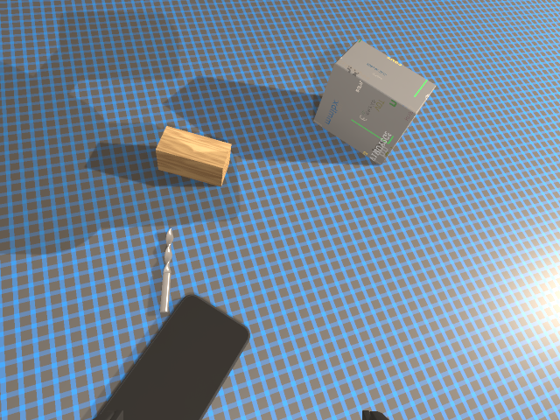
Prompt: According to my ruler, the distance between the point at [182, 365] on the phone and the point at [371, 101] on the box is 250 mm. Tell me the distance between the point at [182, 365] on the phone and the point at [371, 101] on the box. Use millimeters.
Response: 250 mm

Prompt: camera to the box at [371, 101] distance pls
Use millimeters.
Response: ~343 mm

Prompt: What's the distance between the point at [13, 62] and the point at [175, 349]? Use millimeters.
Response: ~301 mm

